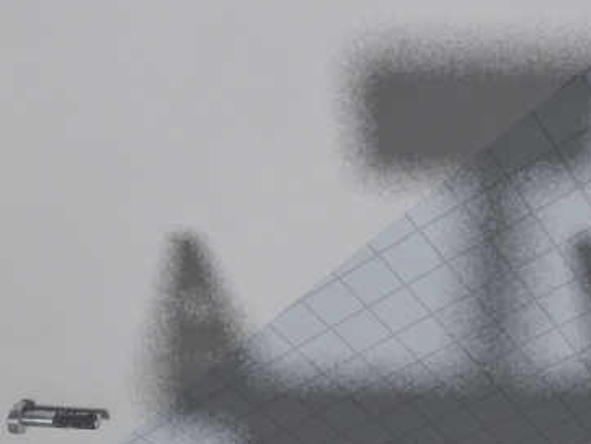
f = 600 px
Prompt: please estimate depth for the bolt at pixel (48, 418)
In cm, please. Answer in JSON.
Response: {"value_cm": 20.1}

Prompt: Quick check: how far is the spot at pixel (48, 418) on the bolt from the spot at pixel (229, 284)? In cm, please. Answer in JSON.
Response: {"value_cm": 7.7}

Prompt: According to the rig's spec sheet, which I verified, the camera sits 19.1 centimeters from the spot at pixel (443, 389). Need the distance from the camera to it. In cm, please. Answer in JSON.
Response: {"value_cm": 19.1}

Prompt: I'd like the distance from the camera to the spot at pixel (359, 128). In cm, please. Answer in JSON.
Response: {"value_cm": 14.3}

